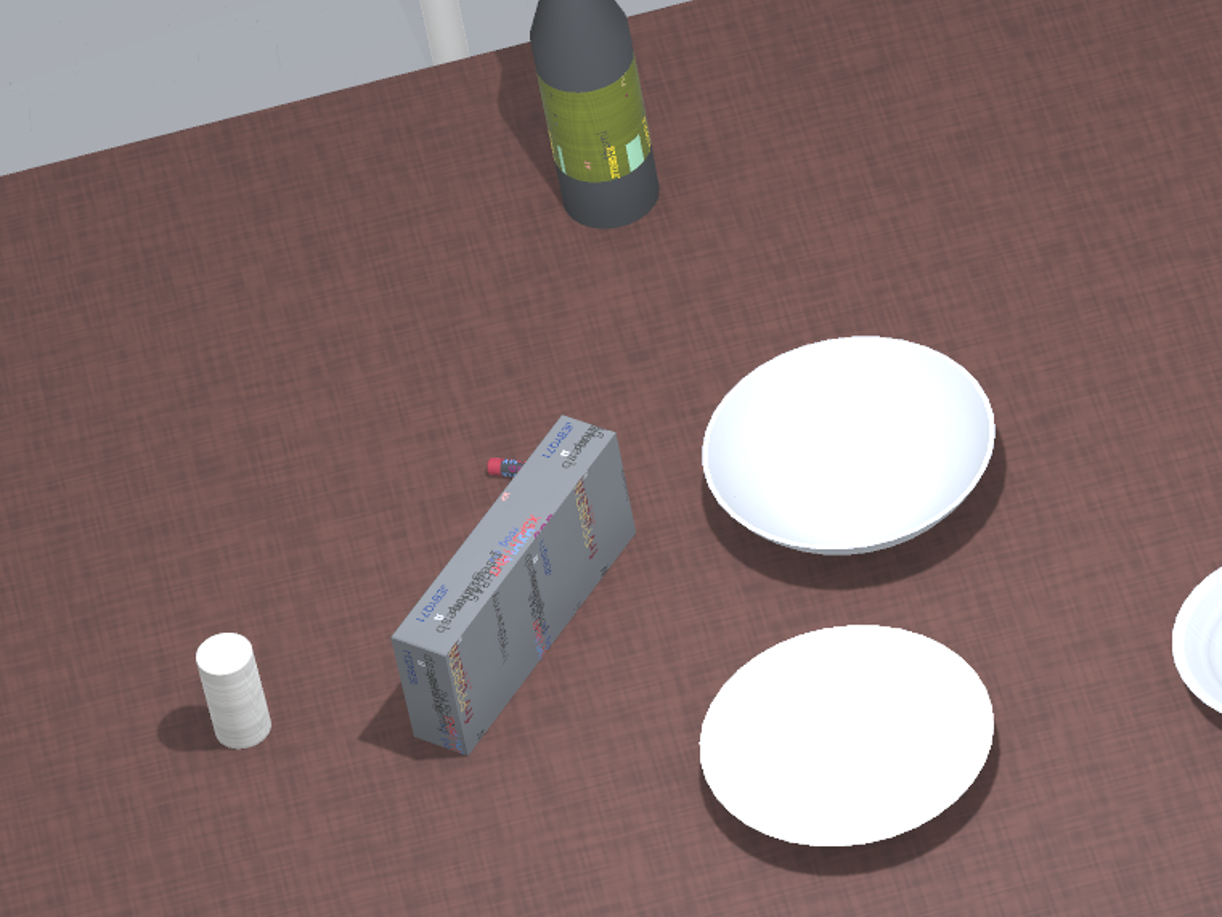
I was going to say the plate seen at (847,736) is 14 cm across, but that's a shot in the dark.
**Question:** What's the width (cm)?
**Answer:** 17

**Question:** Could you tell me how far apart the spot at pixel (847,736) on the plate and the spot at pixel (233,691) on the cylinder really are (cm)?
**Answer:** 35

